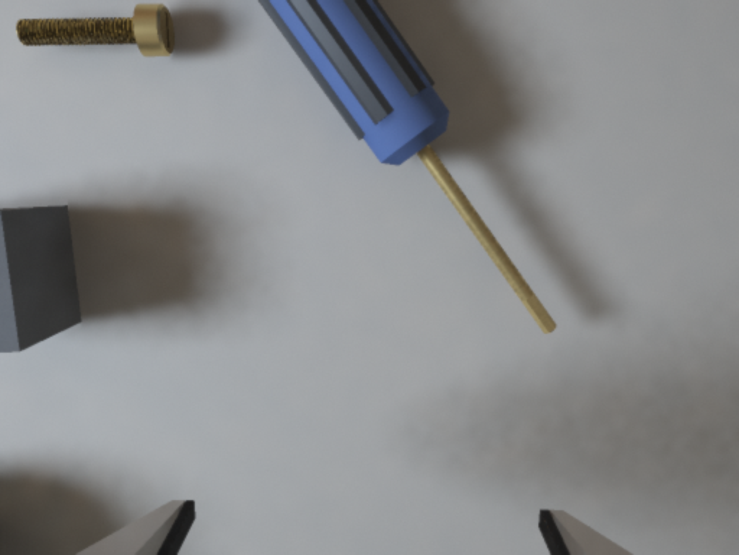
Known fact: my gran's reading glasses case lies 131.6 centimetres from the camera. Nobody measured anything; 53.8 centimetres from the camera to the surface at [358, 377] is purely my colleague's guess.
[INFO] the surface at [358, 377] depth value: 16.3 centimetres.
